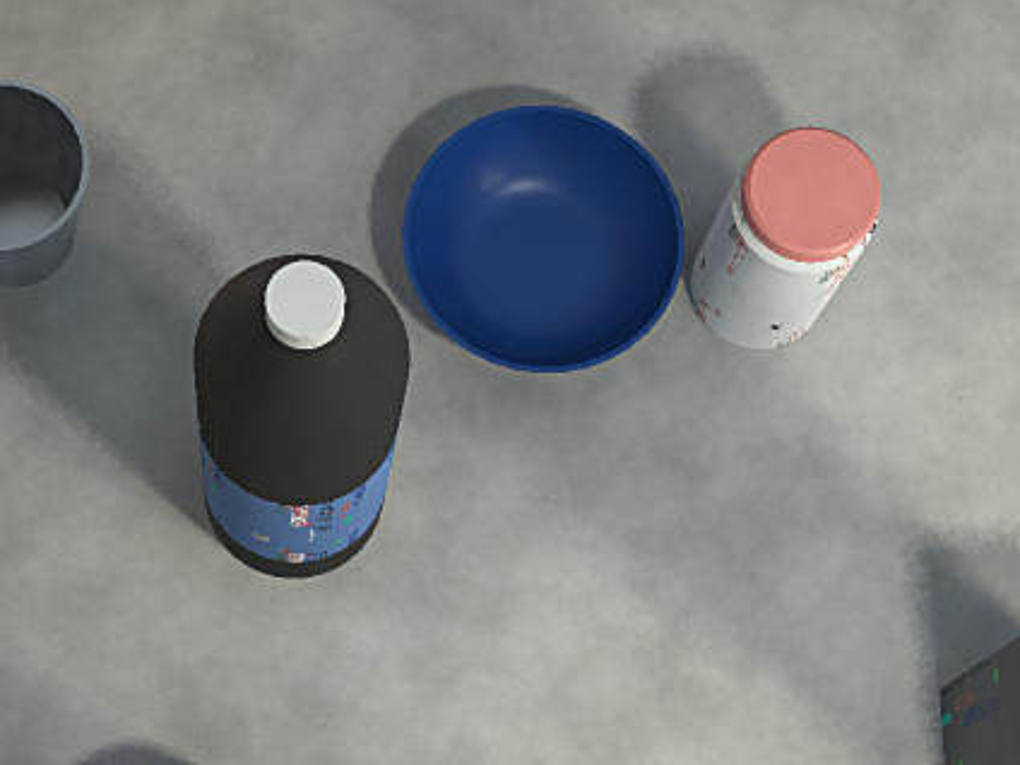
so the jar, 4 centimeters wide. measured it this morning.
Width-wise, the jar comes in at 4 centimeters.
